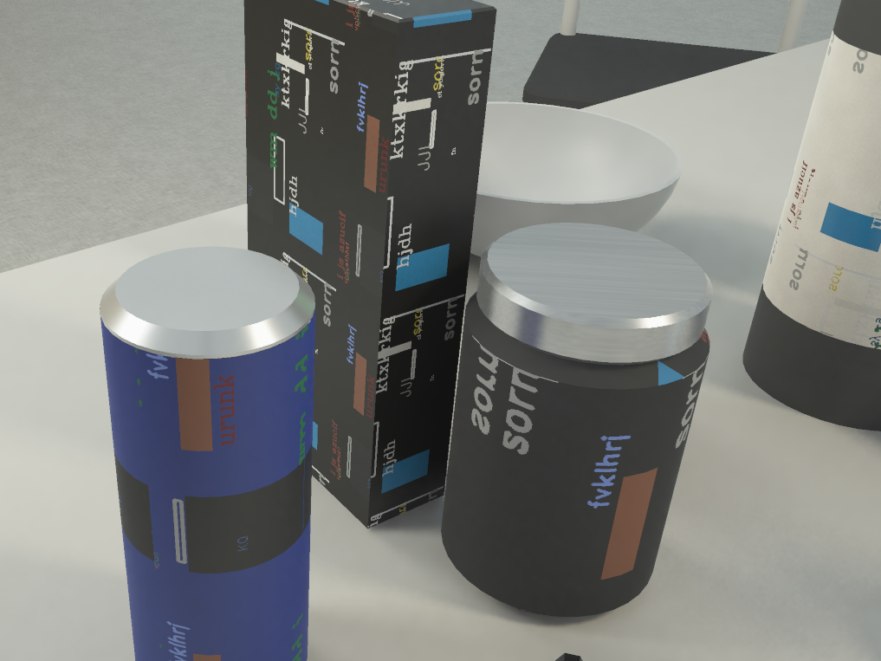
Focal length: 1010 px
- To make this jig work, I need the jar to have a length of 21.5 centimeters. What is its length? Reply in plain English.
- It's about 12.9 centimeters long.
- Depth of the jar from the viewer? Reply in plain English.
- Depth: 29.1 centimeters.
